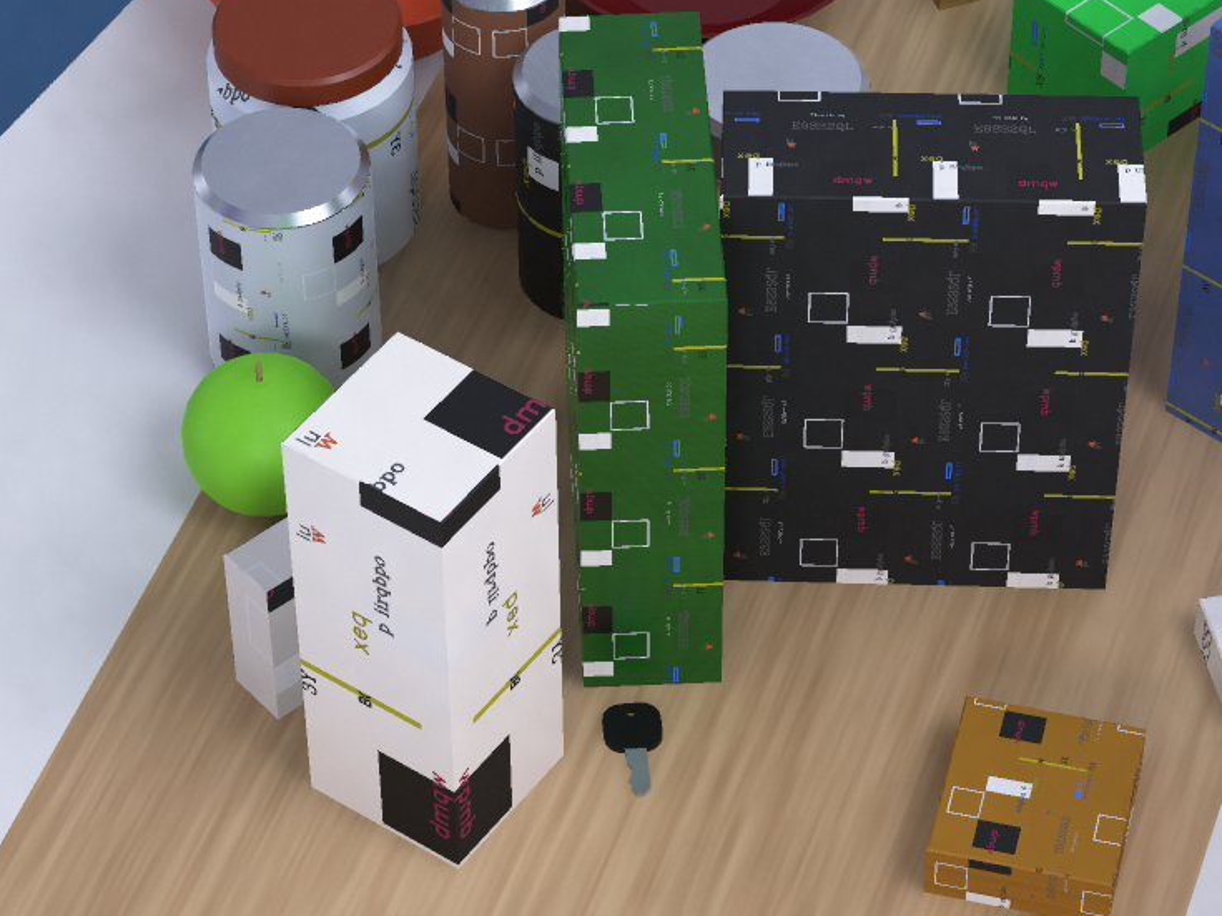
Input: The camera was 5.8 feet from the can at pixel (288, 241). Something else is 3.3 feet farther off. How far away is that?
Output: 9.1 feet
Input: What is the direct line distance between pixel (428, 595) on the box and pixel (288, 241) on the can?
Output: About 0.9 feet
